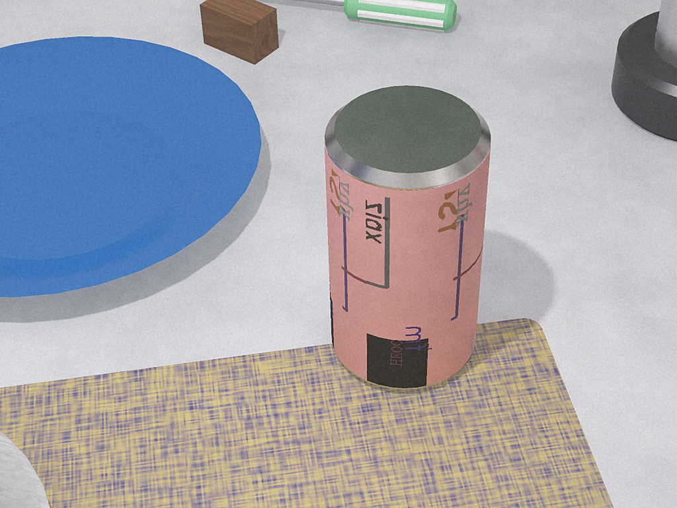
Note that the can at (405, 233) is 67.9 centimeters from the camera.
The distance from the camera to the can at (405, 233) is 67.9 centimeters.
